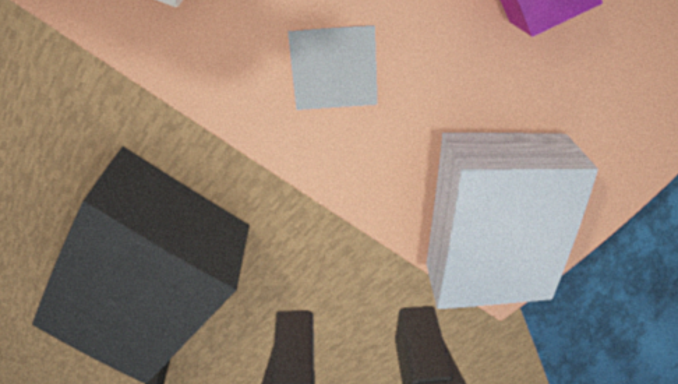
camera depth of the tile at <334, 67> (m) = 0.304
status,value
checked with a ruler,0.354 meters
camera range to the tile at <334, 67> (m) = 0.354
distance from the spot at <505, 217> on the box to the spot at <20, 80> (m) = 1.656
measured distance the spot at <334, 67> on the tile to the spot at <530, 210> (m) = 0.199
